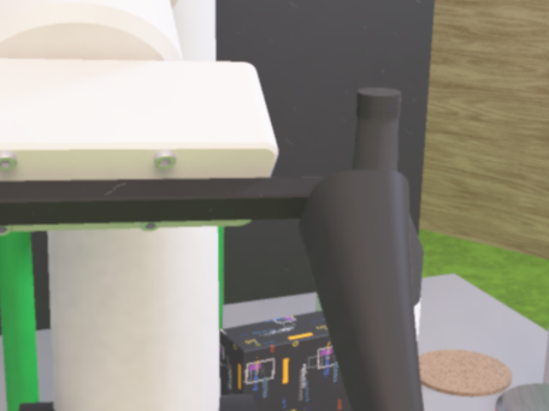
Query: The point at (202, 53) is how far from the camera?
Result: Around 481 millimeters.
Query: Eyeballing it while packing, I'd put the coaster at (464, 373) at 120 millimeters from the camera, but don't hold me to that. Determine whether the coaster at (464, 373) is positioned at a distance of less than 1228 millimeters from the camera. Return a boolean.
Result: True
